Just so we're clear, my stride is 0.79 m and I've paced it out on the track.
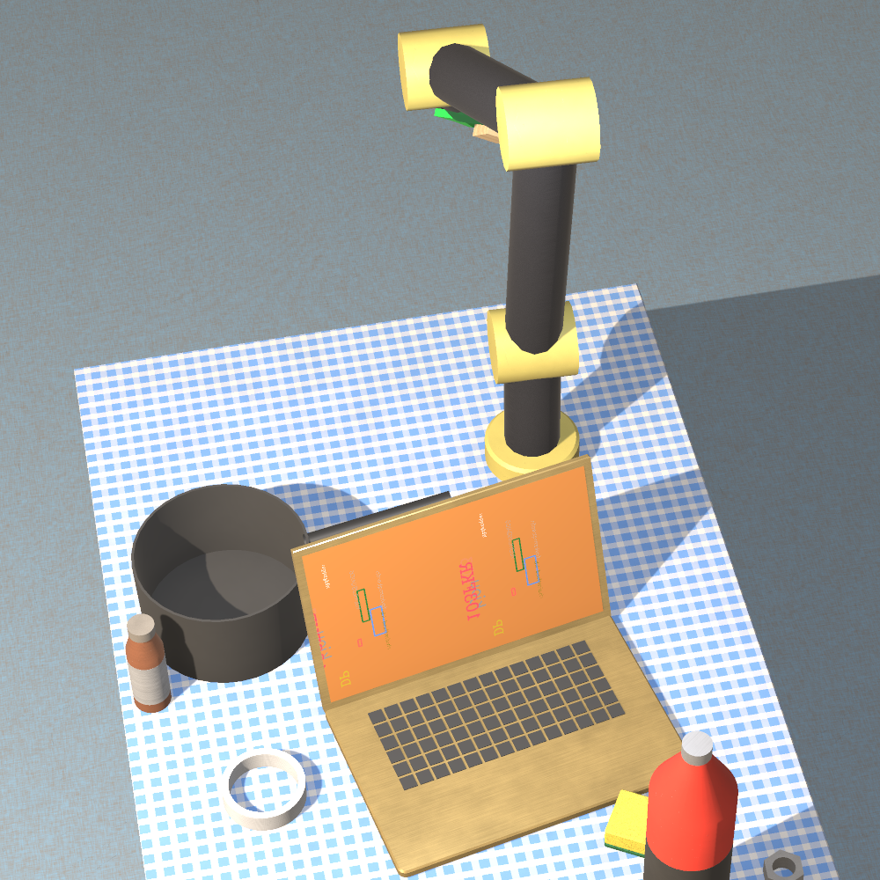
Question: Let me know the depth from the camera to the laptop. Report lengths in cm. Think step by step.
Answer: Real span ≈ 35.0 cm
Edge pixels: (326, 720), (617, 626)
Span in the image = sqrt((617 - 326)^2 + (720 - 626)^2) = 306 px
Focal length ≈ 2740 px
Depth = focal length * real span / span in the image = 2740 * 35.0 / 306 = 313.4 cm
